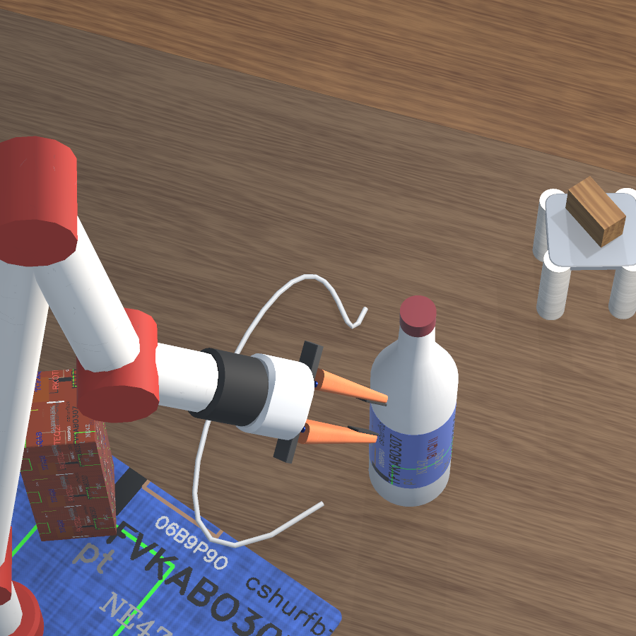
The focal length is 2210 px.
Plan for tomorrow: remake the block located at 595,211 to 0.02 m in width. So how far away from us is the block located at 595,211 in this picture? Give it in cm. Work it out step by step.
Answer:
Actual size ≈ 3.7 cm
Edge pixels: (581, 224), (610, 198)
Size in the image = √((610 - 581)² + (224 - 198)²) = 39 px
Depth = focal length × actual size / size in the image = 2210 × 3.7 / 39 = 209.7 cm
